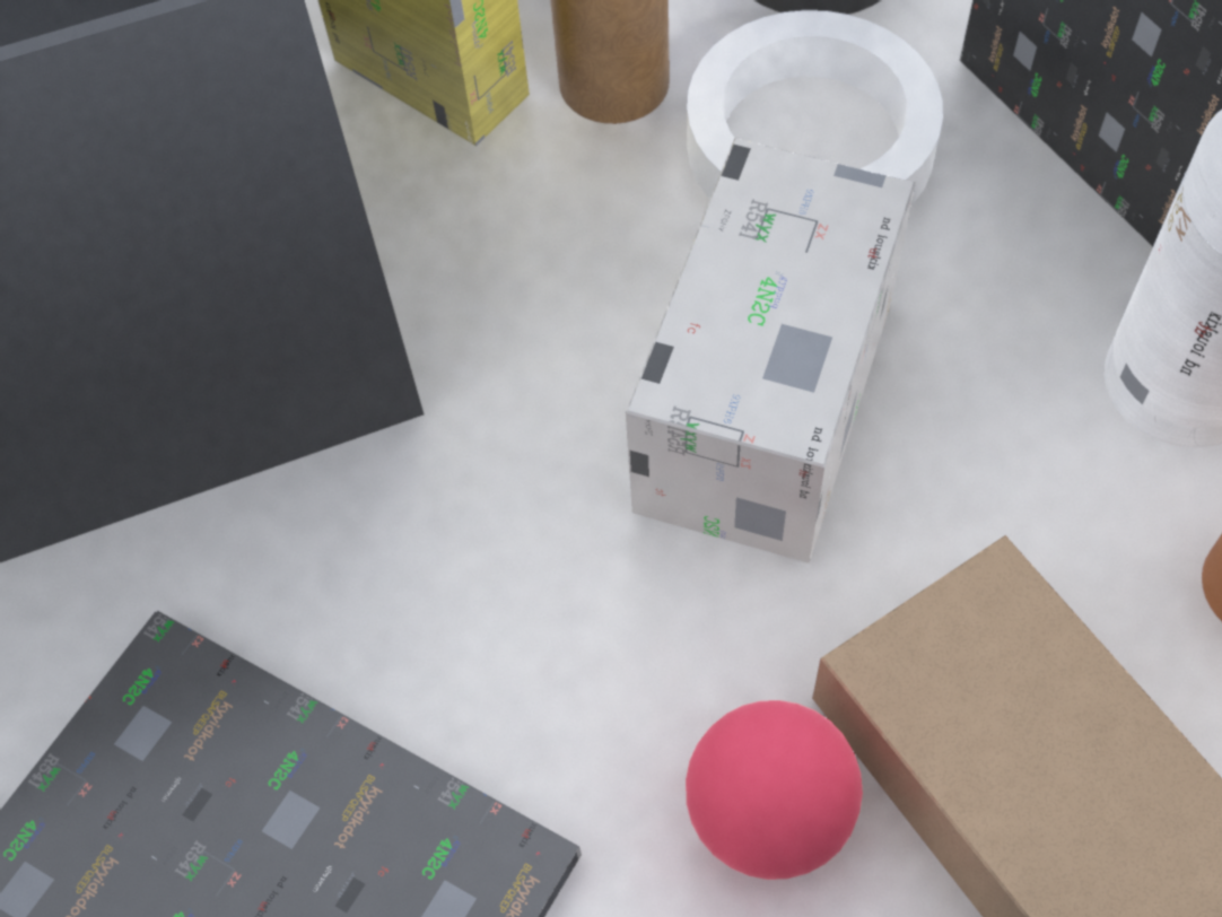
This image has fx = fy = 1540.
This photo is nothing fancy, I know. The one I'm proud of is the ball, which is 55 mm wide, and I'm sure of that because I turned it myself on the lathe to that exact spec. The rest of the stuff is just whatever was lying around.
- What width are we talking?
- 55 mm
